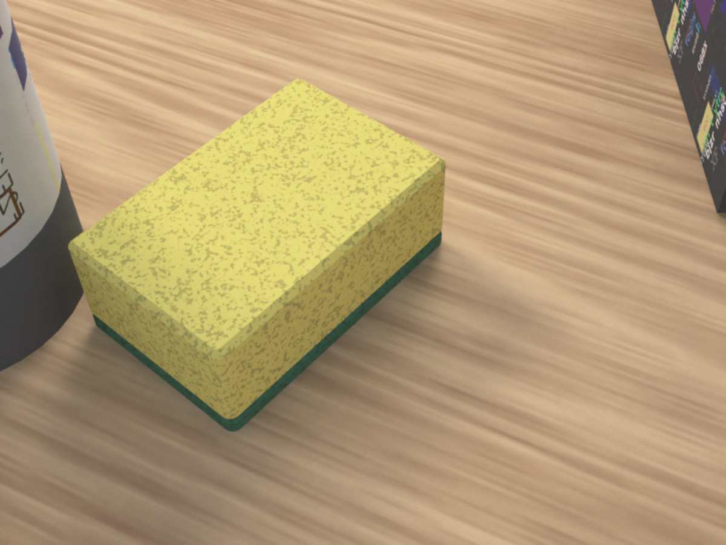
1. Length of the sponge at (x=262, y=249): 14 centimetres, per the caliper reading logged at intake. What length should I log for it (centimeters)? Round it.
14 centimetres
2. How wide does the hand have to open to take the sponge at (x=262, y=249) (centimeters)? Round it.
10 centimetres
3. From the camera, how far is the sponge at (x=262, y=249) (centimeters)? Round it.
39 centimetres
